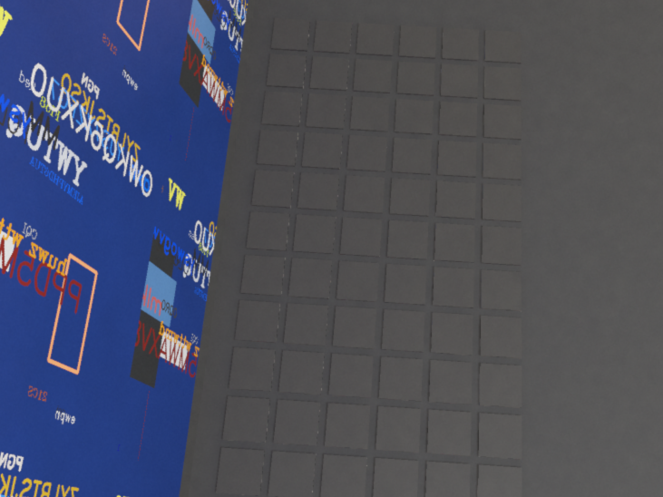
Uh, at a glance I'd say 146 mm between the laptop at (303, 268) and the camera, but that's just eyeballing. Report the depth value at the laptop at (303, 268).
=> 338 mm
